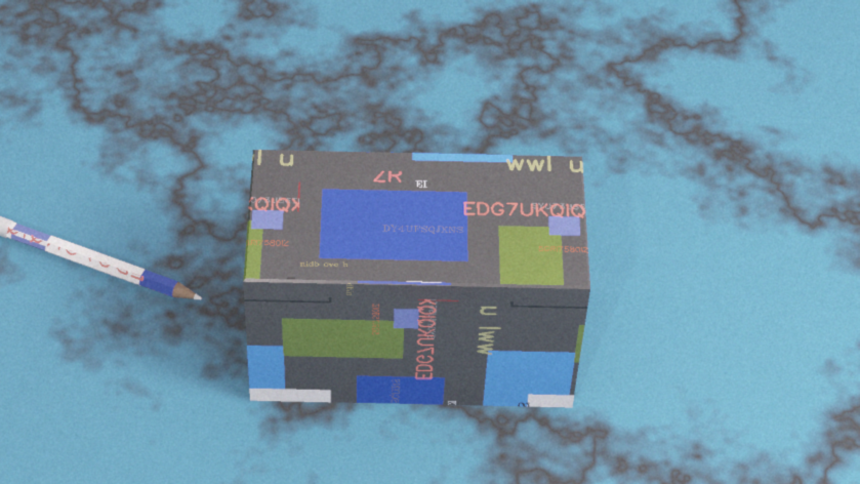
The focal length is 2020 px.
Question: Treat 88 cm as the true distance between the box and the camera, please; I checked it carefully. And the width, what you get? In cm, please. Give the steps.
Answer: Distance ~ 88.0 cm (from the question)
Edges: (244, 274), (589, 282)
Size in pixels = sqrt((589 - 244)**2 + (282 - 274)**2) = 345 px
Physical size = distance * size in pixels / focal length = 88.0 * 345 / 2020 = 15.0 cm
